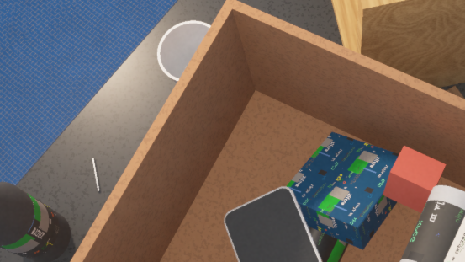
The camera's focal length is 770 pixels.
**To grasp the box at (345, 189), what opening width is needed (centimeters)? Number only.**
10

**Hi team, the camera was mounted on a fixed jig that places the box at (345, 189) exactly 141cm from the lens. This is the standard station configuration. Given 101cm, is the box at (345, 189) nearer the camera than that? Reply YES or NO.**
NO.

